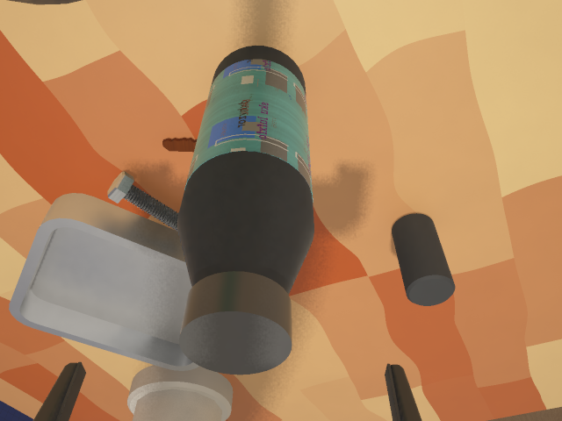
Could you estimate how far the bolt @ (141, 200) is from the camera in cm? Close to 26.7 cm.
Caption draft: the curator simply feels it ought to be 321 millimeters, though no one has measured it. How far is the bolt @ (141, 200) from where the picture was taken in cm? Depth: 26.7 cm.
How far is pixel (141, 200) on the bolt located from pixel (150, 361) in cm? I'd say 15.2 cm.
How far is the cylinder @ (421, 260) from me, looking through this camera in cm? About 25.7 cm from the camera.
